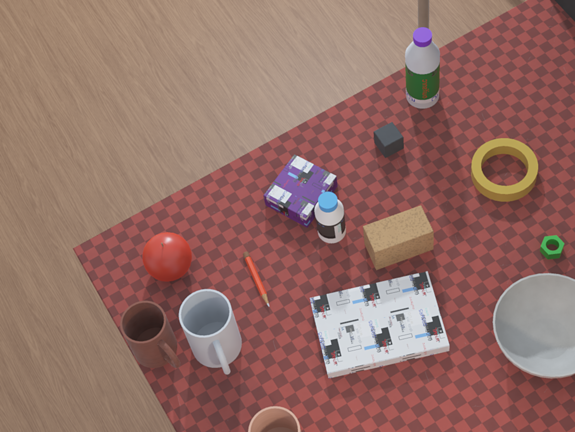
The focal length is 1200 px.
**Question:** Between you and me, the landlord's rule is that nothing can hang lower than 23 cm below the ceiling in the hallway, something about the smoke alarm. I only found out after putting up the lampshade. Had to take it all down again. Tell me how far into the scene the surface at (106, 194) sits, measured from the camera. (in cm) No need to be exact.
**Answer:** approximately 309 cm

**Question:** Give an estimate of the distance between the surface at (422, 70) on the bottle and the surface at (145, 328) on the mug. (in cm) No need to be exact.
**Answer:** approximately 61 cm

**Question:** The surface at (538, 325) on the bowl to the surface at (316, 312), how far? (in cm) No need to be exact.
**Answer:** approximately 34 cm

